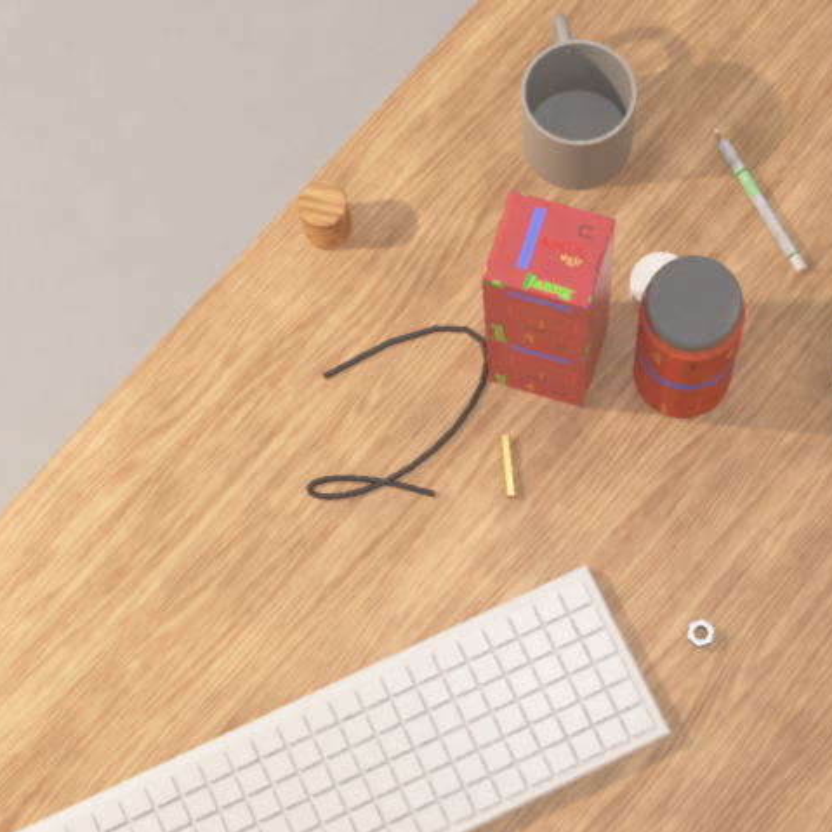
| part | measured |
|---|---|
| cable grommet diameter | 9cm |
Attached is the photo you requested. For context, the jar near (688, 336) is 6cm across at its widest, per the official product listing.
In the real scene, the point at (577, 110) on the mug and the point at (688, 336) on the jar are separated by 26cm, point to point.
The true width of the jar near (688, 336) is 6cm.
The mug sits 158cm from the camera.
